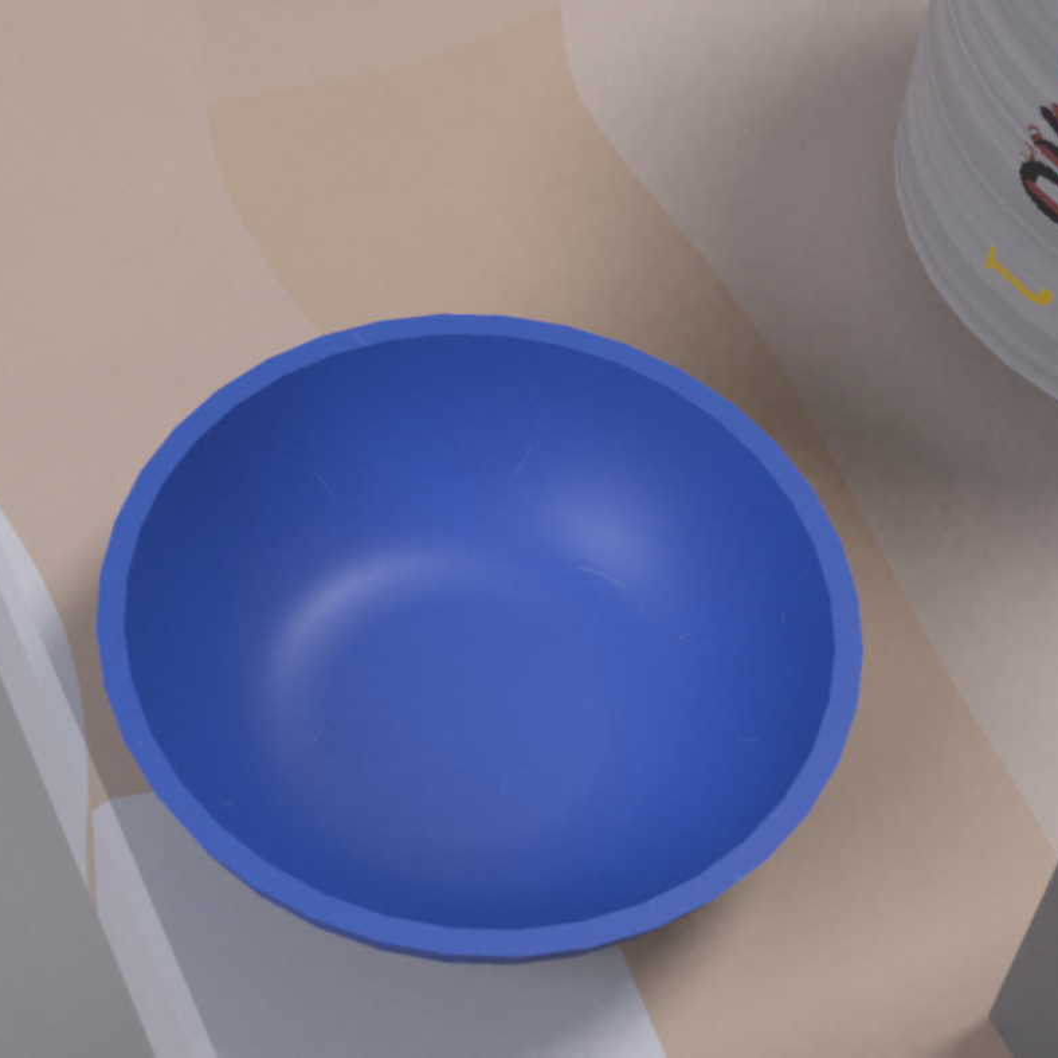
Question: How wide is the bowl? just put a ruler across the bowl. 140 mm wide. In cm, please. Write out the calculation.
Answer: Physical size = 14.0 cm (your figure)
No estimate is needed, so the answer is 14.0 cm.
